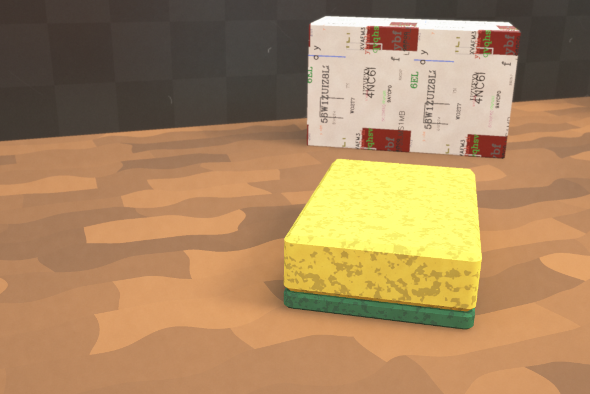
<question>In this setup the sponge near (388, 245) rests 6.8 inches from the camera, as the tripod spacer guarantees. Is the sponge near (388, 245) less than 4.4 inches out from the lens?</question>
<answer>no</answer>
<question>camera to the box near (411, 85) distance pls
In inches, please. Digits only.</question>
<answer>13</answer>
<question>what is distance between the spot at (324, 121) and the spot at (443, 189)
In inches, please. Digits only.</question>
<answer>5.4</answer>
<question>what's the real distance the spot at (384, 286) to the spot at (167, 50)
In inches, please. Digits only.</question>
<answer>13.1</answer>
